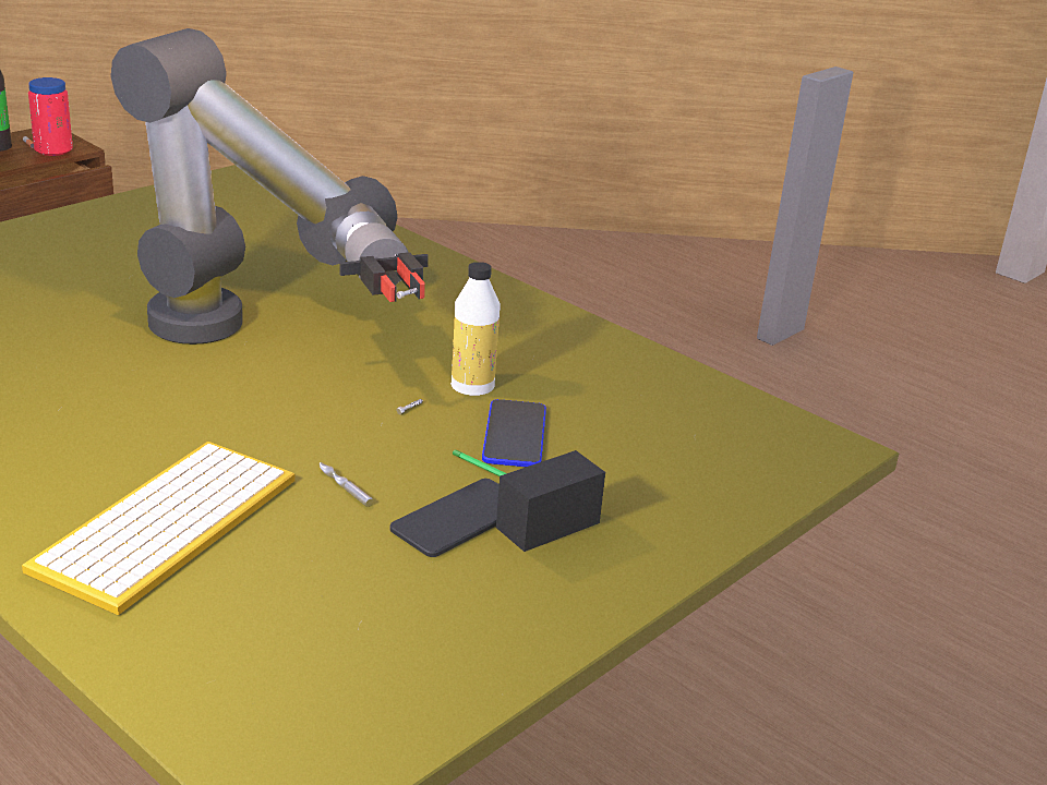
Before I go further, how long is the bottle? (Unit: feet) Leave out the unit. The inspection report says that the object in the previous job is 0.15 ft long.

0.6

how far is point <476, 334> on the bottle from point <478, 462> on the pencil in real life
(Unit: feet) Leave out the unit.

0.7

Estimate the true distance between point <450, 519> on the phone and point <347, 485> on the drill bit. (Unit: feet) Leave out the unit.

0.4

